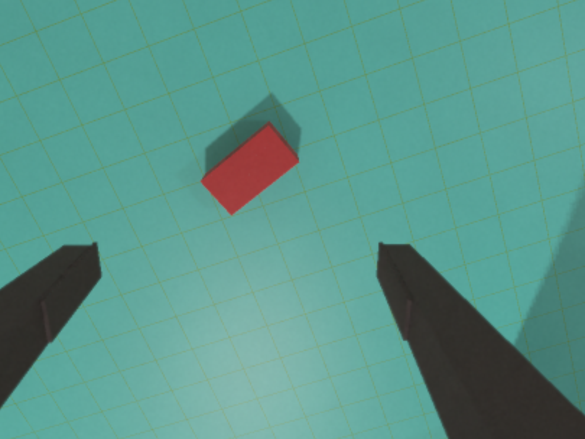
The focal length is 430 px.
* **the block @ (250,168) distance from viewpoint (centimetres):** 23
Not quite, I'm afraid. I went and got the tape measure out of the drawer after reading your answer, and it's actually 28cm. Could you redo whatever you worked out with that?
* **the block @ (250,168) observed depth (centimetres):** 28
